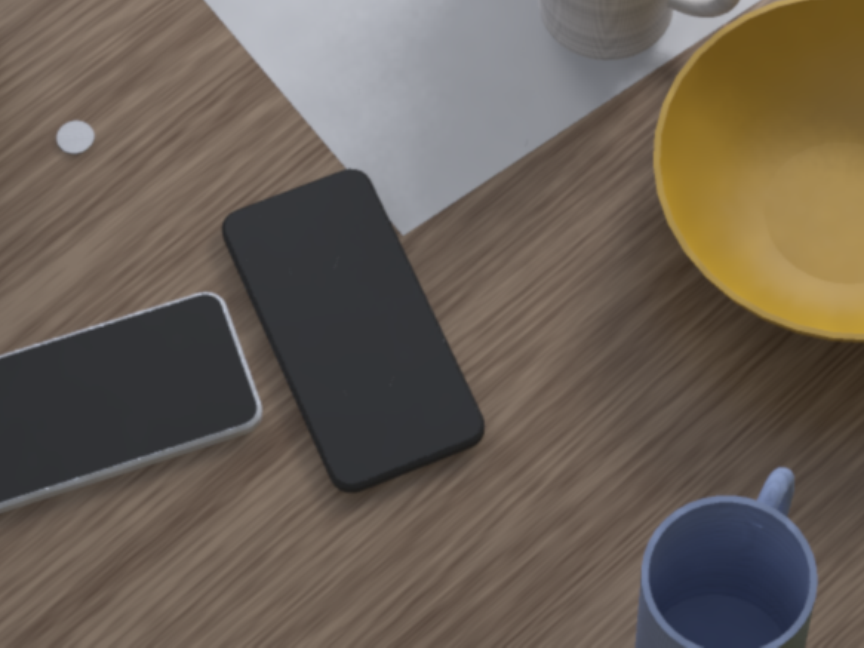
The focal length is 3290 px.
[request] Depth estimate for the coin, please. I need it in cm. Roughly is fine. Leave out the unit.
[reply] 163
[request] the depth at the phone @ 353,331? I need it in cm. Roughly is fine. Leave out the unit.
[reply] 157
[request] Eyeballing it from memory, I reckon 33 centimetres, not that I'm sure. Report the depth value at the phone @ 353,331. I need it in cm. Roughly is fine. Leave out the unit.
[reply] 157
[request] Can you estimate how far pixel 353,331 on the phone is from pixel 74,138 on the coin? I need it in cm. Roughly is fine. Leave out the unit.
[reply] 18
